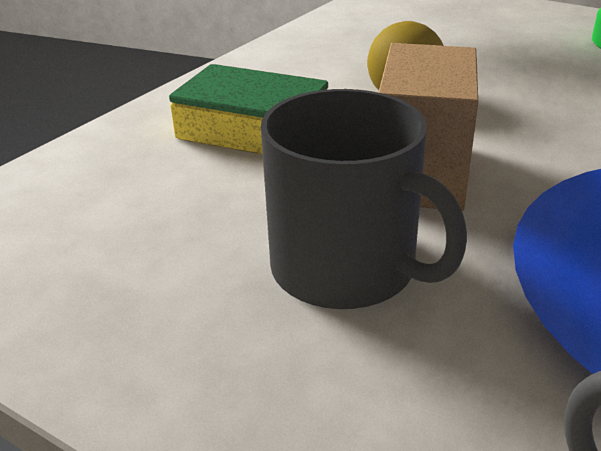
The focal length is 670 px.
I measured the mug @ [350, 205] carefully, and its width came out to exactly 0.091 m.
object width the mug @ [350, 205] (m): 0.091
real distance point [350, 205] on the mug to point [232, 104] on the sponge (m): 0.185
